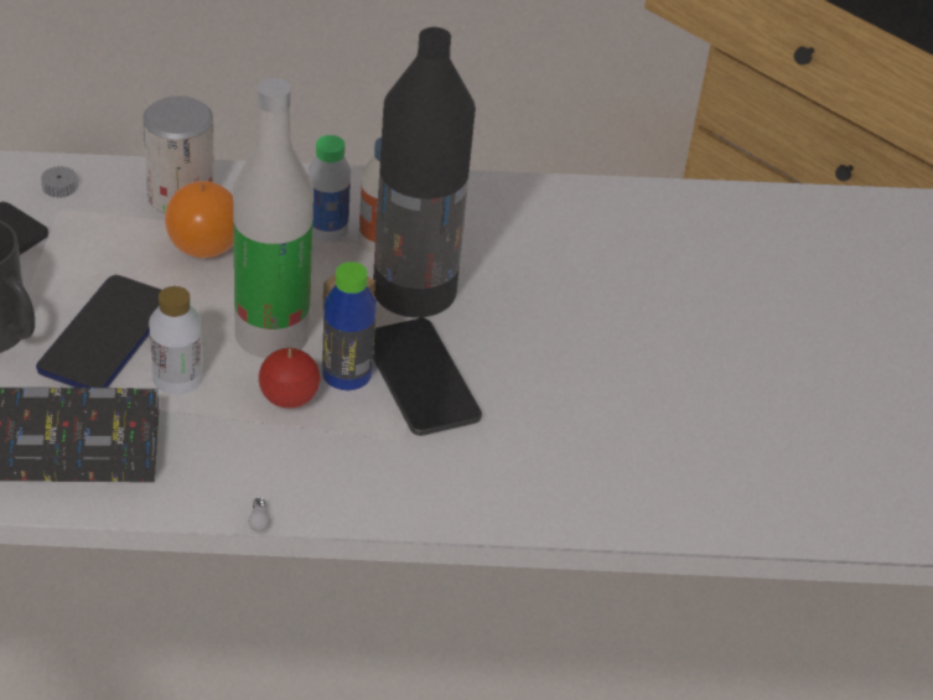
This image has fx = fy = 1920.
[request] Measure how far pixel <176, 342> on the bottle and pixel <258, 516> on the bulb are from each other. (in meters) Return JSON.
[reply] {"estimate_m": 0.2}
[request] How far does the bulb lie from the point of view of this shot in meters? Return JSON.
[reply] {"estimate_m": 1.76}
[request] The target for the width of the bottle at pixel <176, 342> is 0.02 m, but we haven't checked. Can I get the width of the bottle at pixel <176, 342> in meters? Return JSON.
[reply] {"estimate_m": 0.05}
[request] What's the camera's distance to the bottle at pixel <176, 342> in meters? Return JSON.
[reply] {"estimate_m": 1.84}
